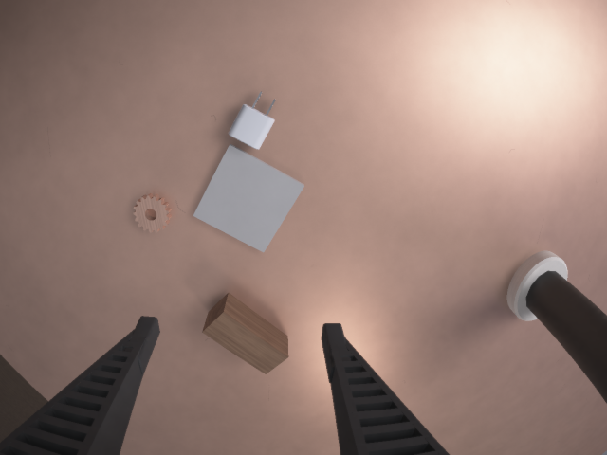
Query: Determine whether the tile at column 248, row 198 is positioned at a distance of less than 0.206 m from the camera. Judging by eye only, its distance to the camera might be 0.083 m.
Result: No
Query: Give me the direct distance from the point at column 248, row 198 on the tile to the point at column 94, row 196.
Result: Somewhere around 0.155 m.
